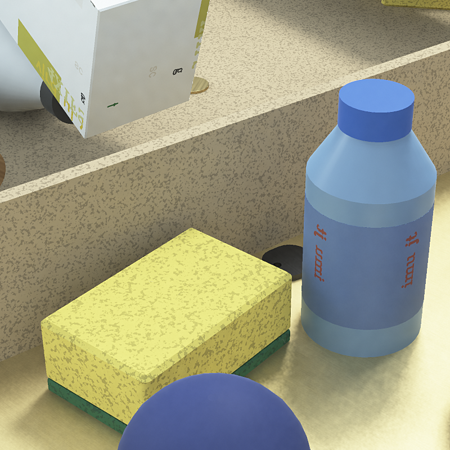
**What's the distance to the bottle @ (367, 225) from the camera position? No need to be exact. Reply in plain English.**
It's roughly 0.46 m from the lens.

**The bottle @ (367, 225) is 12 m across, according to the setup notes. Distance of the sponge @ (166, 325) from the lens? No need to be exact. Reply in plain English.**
About 0.45 m from the camera.

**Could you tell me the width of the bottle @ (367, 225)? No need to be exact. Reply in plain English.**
It looks closer to 0.05 m, so I'd double-check that 12 m.

